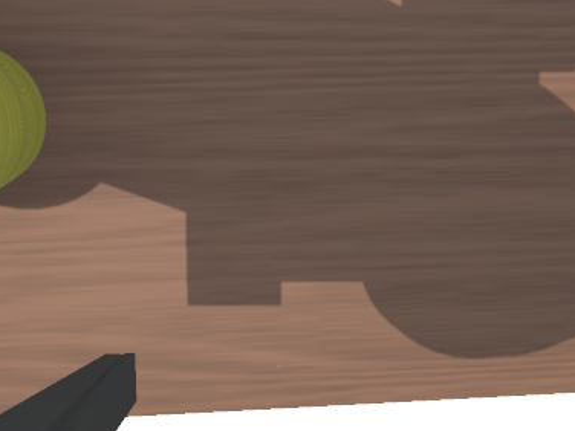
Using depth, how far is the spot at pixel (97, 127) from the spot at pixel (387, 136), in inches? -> 3.7 in.
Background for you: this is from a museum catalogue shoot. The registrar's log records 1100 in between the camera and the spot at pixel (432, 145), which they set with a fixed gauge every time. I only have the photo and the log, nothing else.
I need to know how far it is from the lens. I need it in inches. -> That 1100 in doesn't fit this picture. I'd estimate 7.9 in.
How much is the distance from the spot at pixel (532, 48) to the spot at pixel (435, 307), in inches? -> 3.7 in.
